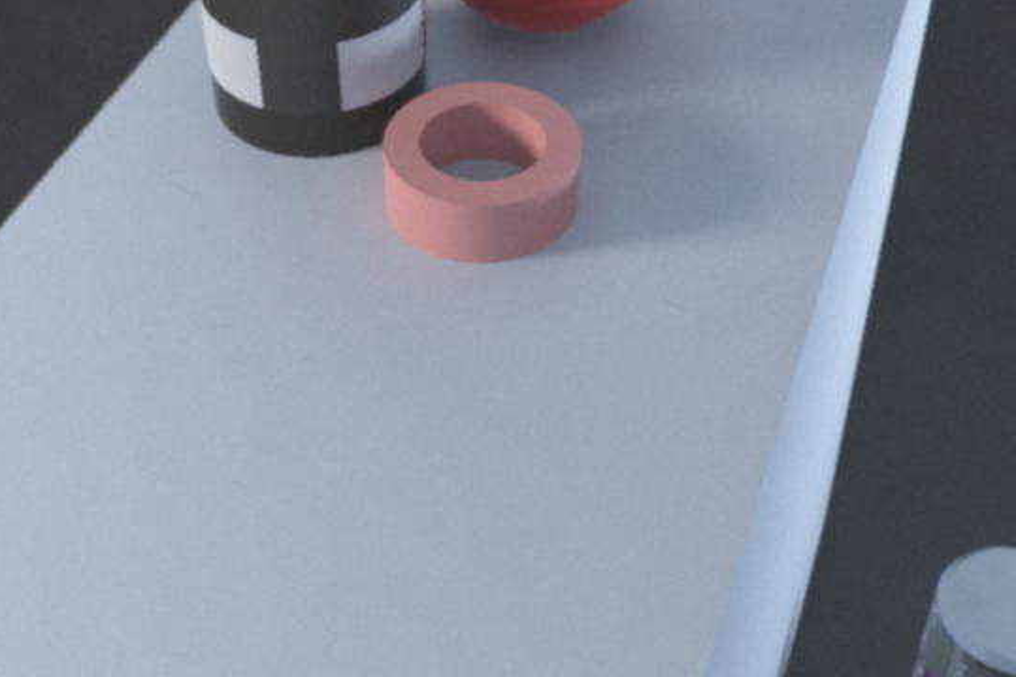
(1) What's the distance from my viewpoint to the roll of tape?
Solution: That's 405 millimetres.
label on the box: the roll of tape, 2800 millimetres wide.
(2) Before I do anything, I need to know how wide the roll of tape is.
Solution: 2800 millimetres can't be right. It looks like about 48 millimetres.
